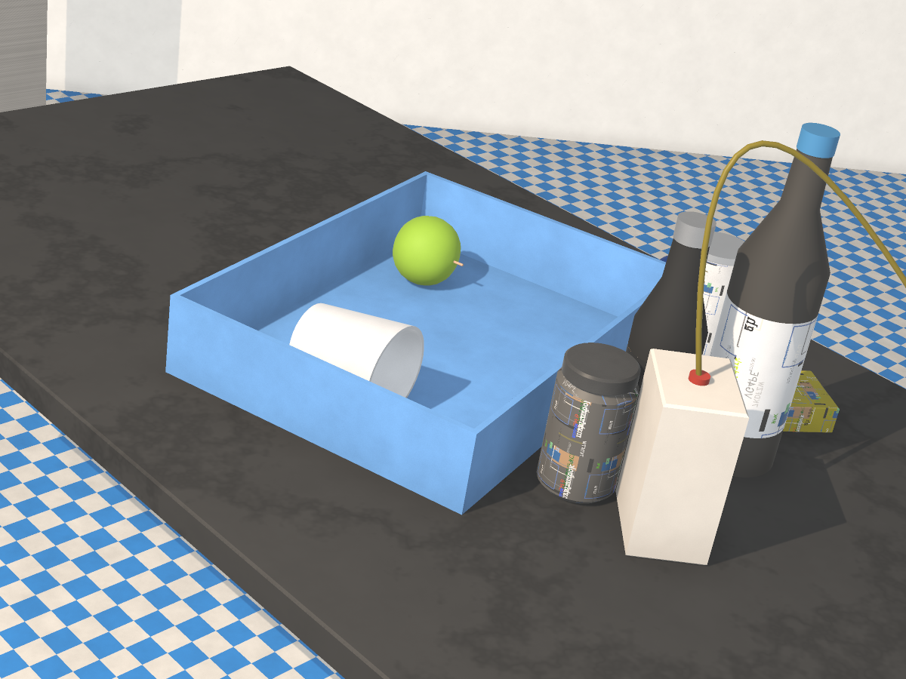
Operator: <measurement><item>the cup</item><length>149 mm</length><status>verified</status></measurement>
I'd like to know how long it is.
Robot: 149 mm.
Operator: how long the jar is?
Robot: 173 mm.
